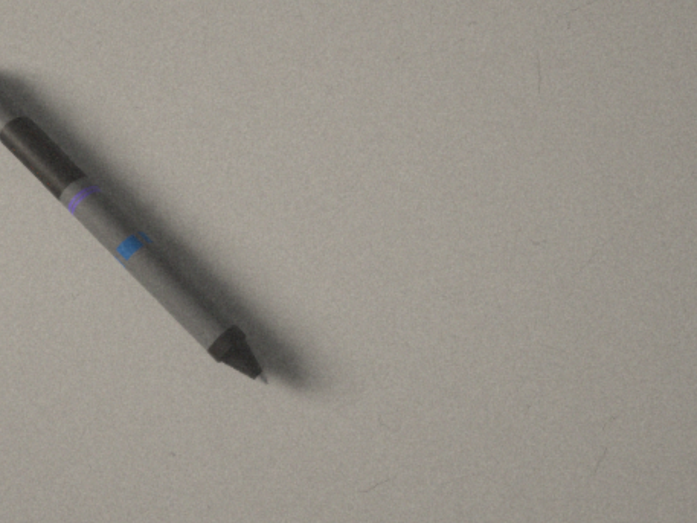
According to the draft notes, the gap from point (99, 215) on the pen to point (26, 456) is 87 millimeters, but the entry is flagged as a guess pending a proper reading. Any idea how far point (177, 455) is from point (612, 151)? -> roughly 147 millimeters
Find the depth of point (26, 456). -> roughly 157 millimeters
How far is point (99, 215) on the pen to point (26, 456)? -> roughly 68 millimeters
